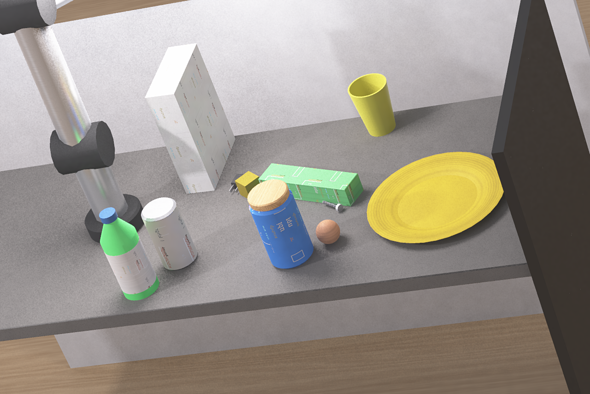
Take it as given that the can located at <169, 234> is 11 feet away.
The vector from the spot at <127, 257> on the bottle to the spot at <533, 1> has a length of 2.4 feet.
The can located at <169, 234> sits 11 feet from the camera.
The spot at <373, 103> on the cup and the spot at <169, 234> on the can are 1.3 feet apart.
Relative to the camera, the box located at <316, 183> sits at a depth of 11.2 feet.
